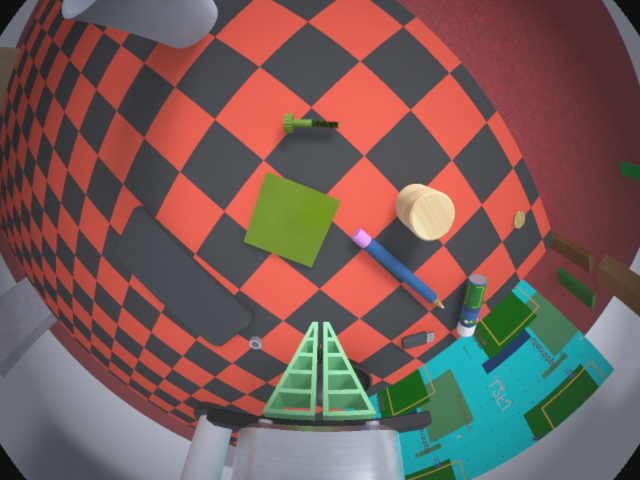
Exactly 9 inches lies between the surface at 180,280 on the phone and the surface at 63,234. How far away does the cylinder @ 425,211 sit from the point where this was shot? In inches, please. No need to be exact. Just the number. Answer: 6
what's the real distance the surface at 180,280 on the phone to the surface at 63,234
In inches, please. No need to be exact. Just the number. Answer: 9
